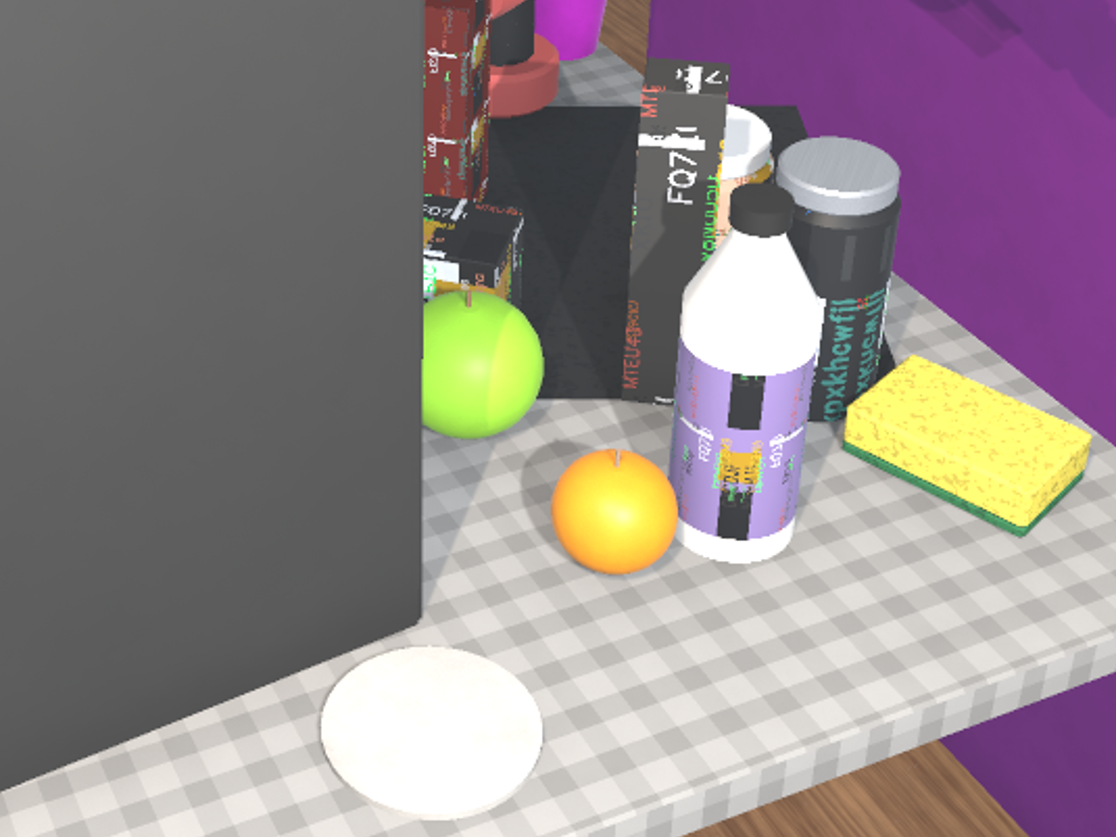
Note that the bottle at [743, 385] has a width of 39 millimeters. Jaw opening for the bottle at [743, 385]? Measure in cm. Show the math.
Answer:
Actual size ≈ 3.9 cm (as stated)
So the width is 3.9 cm.
